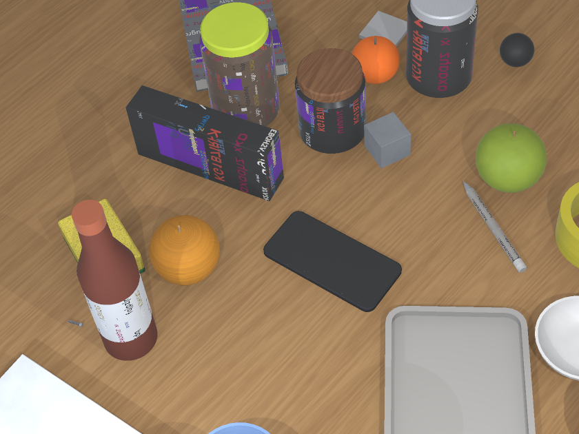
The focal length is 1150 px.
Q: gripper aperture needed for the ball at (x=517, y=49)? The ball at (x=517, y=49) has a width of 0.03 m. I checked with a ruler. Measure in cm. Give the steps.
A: Physical size = 3.0 cm (as stated)
No estimate is needed, so the answer is 3.0 cm.
